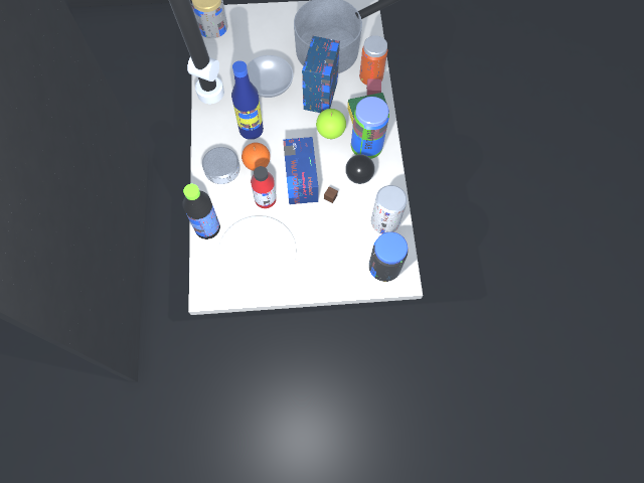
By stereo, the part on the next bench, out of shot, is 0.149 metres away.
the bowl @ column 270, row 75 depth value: 1.441 metres.
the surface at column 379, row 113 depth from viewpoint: 1.227 metres.
